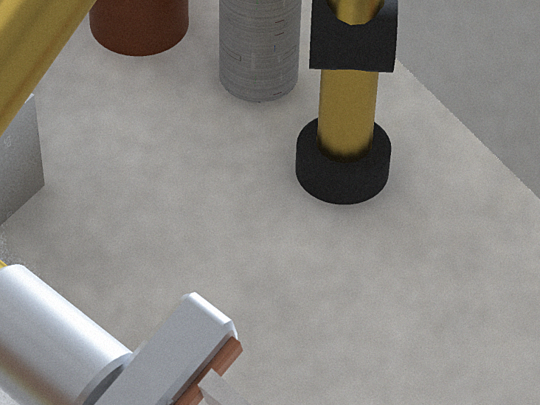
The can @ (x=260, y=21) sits 133cm from the camera.
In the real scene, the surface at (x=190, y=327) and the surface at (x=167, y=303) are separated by 45cm, point to point.
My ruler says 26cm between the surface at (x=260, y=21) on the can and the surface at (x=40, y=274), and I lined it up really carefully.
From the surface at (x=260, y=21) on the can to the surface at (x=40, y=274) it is 26cm.
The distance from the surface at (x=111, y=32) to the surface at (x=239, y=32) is 13cm.
